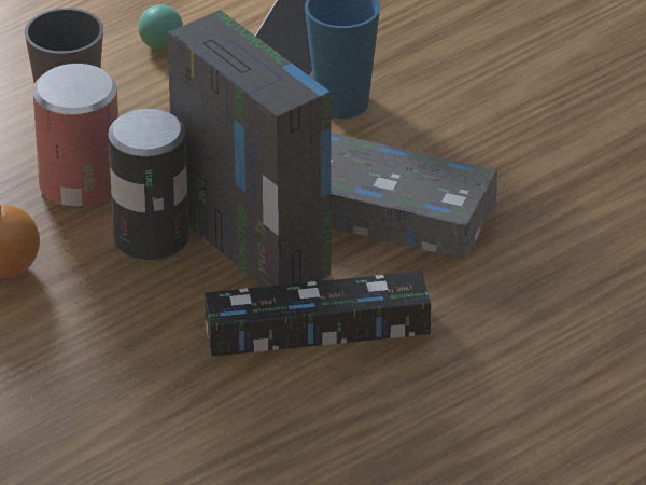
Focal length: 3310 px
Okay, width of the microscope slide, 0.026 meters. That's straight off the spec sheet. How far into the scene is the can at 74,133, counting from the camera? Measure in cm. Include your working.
Actual span ≈ 6.4 cm
Edge pixels: (36, 135), (108, 135)
Span in pixels = 108 - 36 = 72 px
Distance from the camera = focal length · actual span / span in pixels = 3310 · 6.4 / 72 = 294.2 cm
